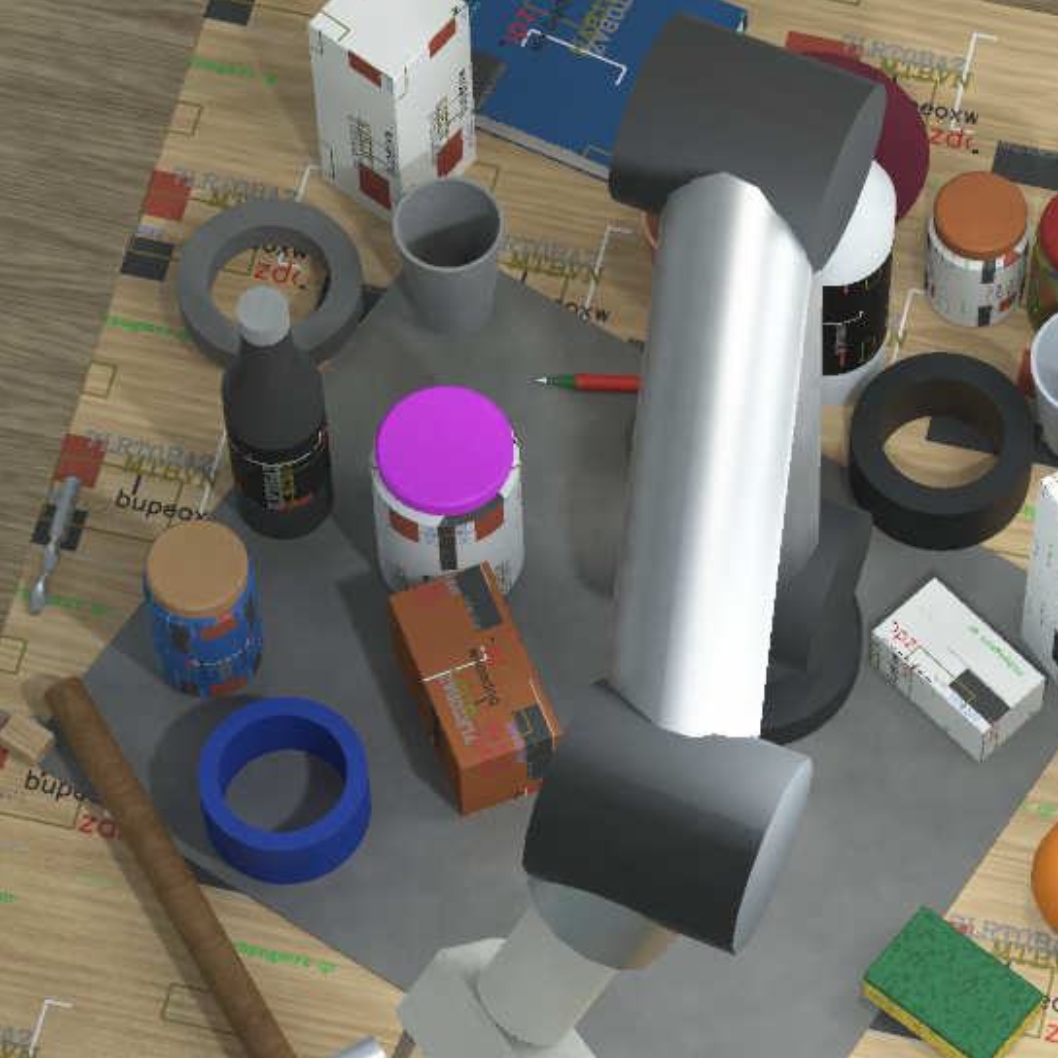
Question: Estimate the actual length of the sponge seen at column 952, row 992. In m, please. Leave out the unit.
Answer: 0.09

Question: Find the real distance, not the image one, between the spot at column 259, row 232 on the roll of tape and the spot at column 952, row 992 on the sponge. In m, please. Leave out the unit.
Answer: 0.67

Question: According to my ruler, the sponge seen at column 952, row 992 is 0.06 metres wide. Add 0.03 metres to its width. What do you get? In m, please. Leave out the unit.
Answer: 0.09

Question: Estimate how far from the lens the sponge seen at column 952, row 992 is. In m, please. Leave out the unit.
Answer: 3.14

